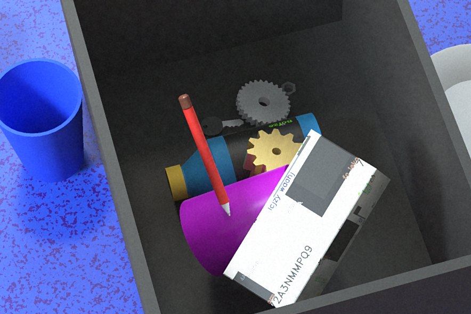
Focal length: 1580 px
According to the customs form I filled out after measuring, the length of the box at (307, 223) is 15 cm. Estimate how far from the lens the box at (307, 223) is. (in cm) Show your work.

Real size ≈ 15.0 cm (as stated)
Endpoints: (262, 298), (351, 153)
Size in the image = sqrt((351 - 262)^2 + (298 - 153)^2) = 170 px
Depth = focal length * real size / size in the image = 1580 * 15.0 / 170 = 139.4 cm
